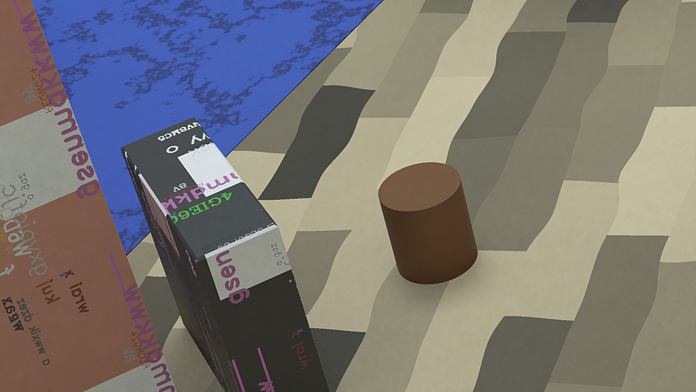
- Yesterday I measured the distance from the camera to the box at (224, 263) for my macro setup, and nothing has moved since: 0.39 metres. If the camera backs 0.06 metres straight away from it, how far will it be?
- 0.45 metres
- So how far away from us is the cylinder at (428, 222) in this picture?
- 0.446 metres
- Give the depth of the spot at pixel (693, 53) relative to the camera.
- 0.52 metres
